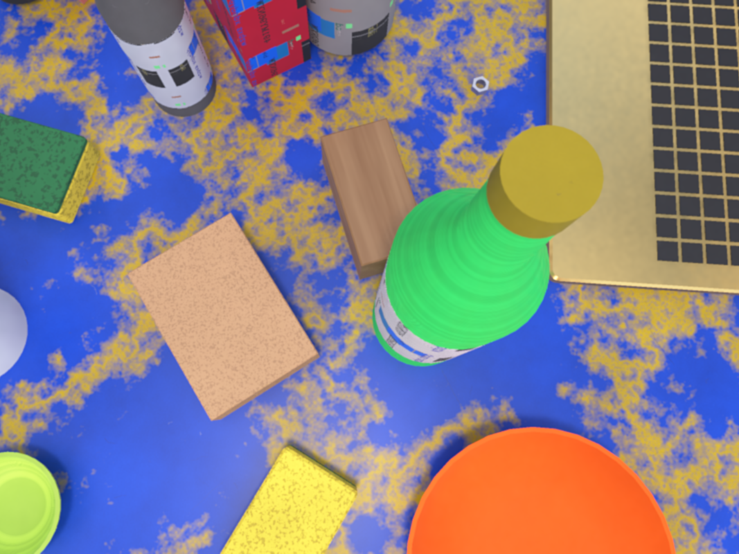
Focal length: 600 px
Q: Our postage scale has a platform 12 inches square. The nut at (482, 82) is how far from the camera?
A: About 20.1 inches.
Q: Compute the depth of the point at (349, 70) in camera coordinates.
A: About 20.1 inches.
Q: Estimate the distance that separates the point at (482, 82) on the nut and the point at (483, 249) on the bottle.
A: About 13.2 inches.
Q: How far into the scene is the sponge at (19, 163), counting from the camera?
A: About 17.7 inches.
